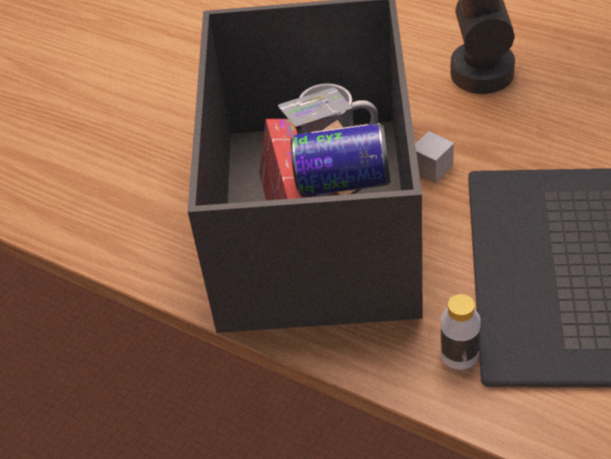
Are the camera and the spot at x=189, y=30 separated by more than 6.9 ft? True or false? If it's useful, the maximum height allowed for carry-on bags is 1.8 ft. False
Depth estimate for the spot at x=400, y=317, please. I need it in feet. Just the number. 4.3
